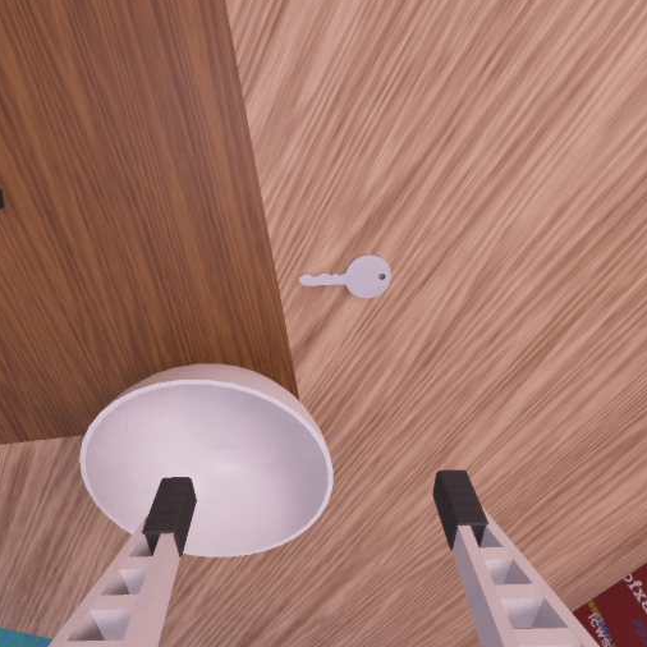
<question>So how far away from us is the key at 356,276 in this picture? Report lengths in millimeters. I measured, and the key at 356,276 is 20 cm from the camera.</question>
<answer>200 millimeters</answer>
